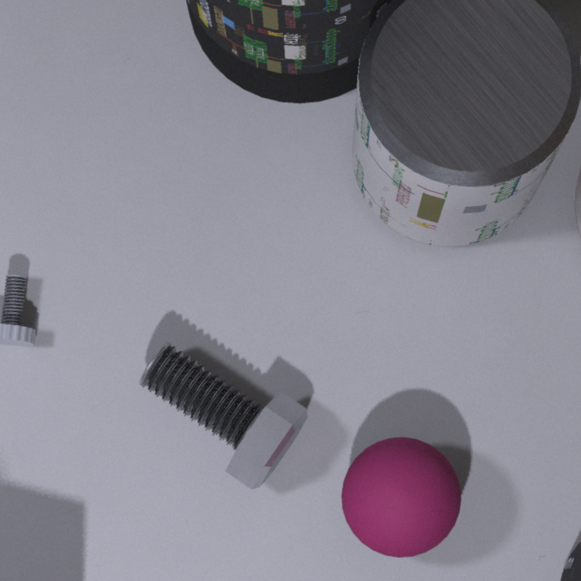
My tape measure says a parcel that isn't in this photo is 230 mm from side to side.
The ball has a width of 43 mm.
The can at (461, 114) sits 585 mm from the camera.
